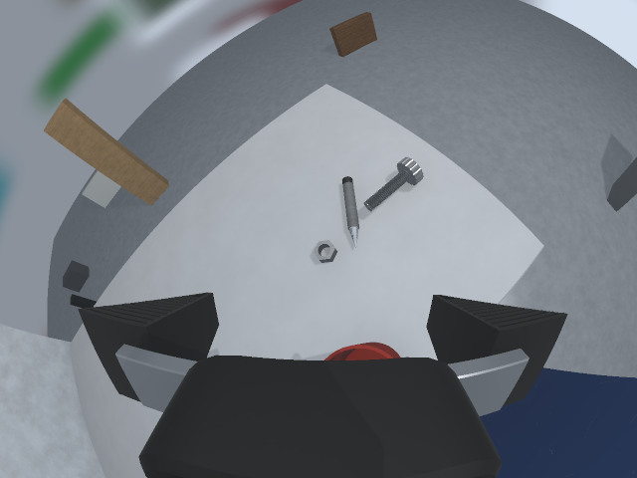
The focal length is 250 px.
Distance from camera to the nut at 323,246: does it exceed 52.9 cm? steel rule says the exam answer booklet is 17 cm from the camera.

no

